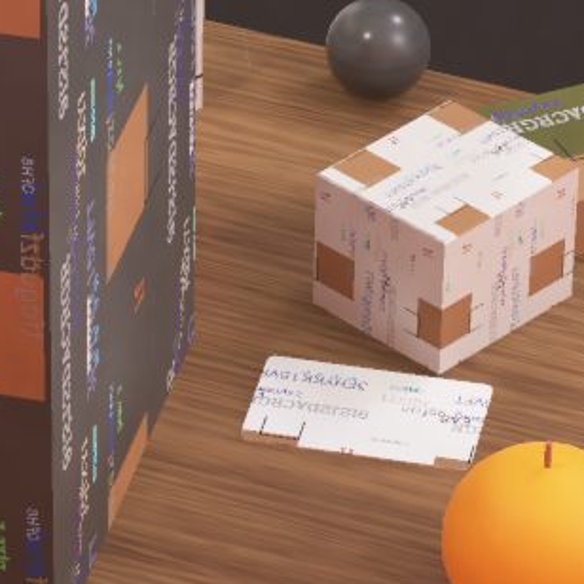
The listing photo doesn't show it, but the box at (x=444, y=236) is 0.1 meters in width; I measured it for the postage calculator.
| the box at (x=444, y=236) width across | 0.1 meters |
